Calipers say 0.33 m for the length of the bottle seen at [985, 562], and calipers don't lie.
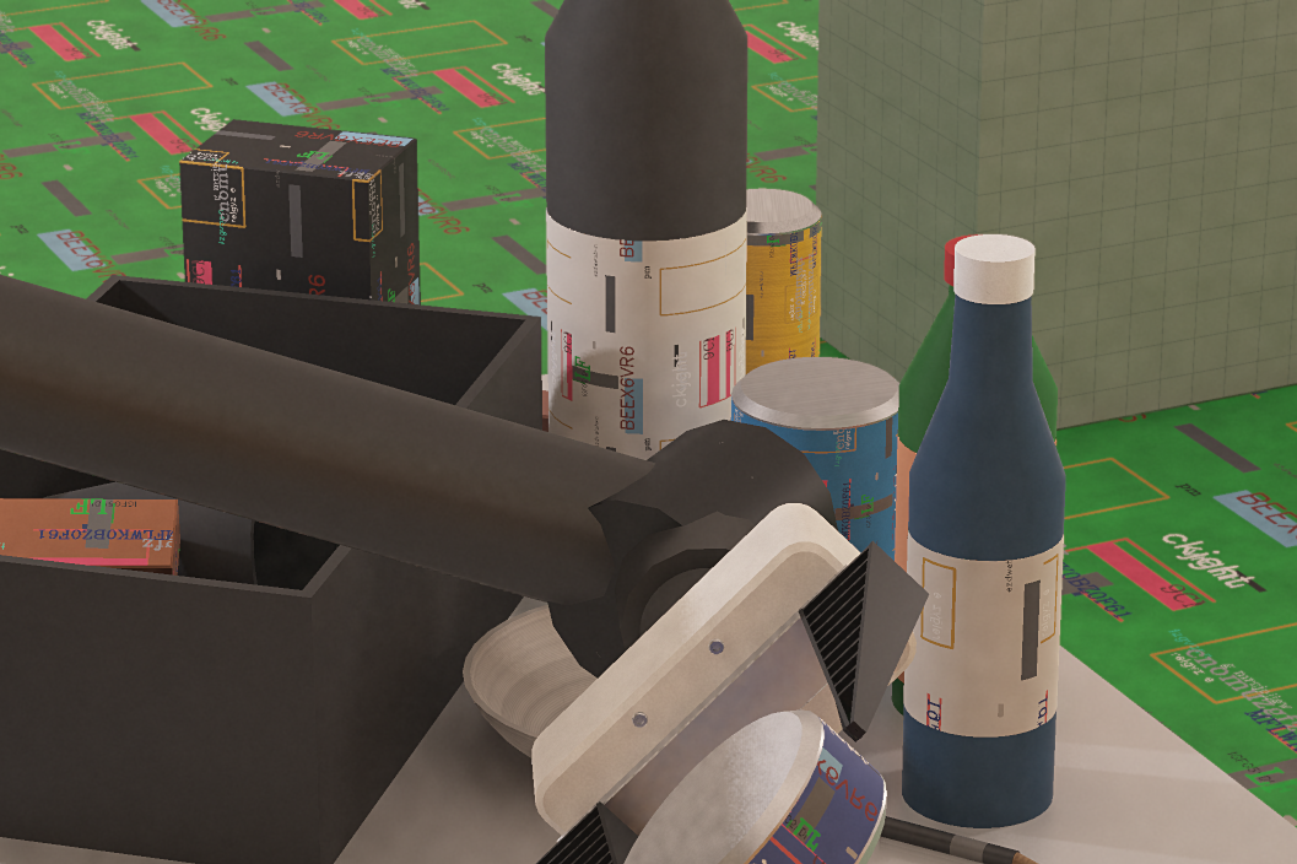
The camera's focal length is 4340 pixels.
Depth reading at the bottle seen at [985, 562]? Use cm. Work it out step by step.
Physical size = 33.0 cm (your figure)
Endpoints: (976, 828), (995, 235)
Size in the image = sqrt((995 - 976)**2 + (828 - 235)**2) = 593 px
Distance = focal length * physical size / size in the image = 4340 * 33.0 / 593 = 241.5 cm
